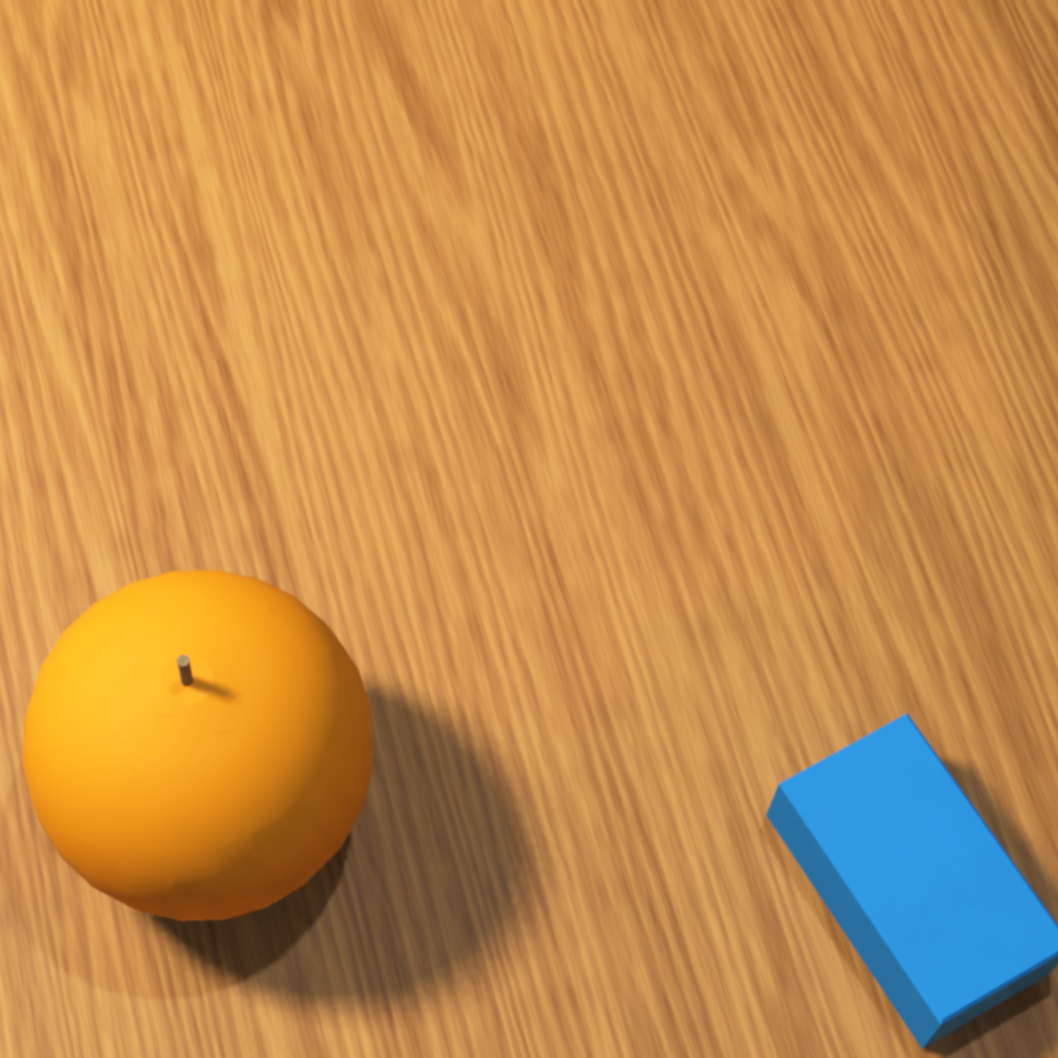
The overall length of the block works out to 6 centimeters.
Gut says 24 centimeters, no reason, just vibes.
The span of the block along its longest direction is 6 centimeters.
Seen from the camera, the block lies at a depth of 51 centimeters.
